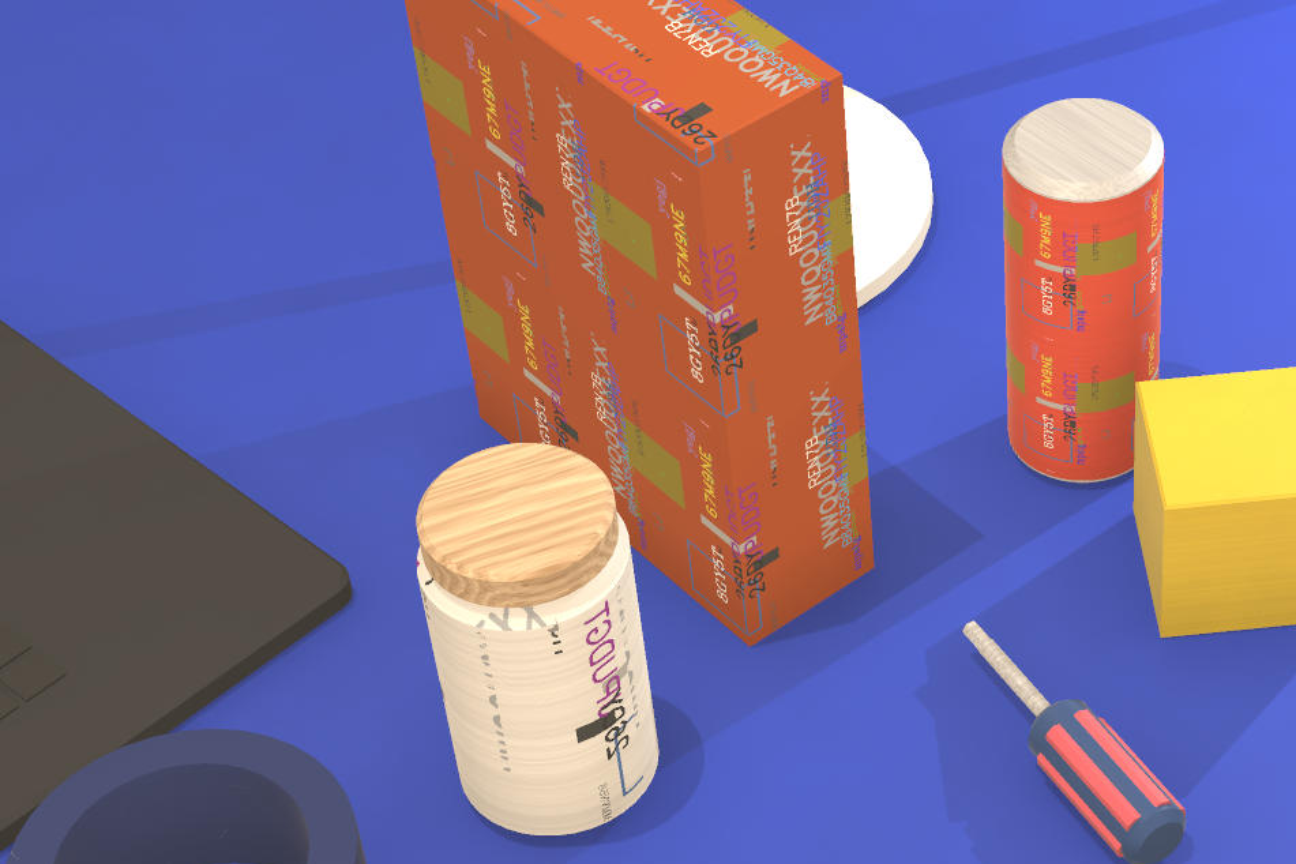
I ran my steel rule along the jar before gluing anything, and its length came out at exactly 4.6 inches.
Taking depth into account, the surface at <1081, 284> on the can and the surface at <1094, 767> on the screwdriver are 6 inches apart.
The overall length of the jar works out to 4.6 inches.
